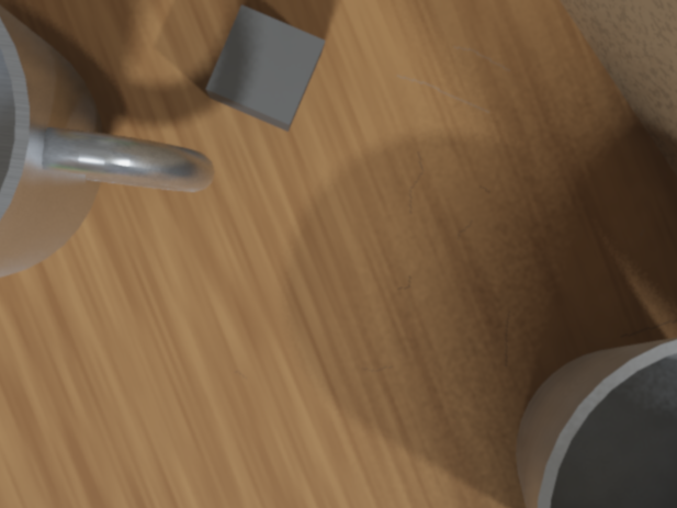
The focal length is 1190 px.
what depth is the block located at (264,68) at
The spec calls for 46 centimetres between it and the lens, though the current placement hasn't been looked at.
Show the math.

Actual span ~ 2.6 cm
Endpoints: (223, 50), (306, 86)
Span in pixels = sqrt((306 - 223)**2 + (86 - 50)**2) = 90 px
Depth = focal length * actual span / span in pixels = 1190 * 2.6 / 90 = 34.4 cm
